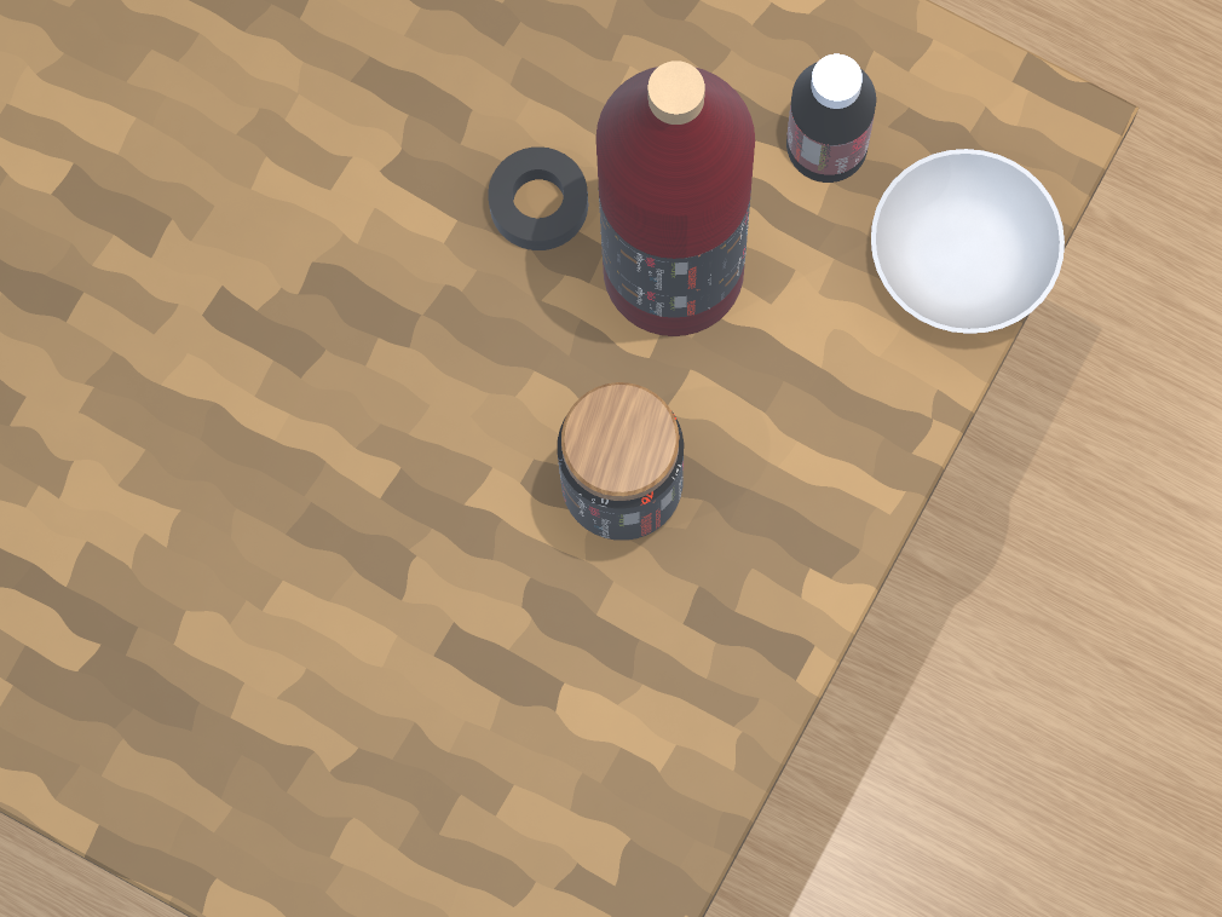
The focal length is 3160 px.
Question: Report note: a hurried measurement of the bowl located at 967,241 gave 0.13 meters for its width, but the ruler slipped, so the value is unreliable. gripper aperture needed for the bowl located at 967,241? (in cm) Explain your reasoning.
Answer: Depth ≈ 195.1 cm
Edges: (871, 241), (1064, 241)
Apparent size = 1064 − 871 = 193 px
Physical size = depth × apparent size ÷ focal length = 195.1 × 193 ÷ 3160 = 11.9 cm
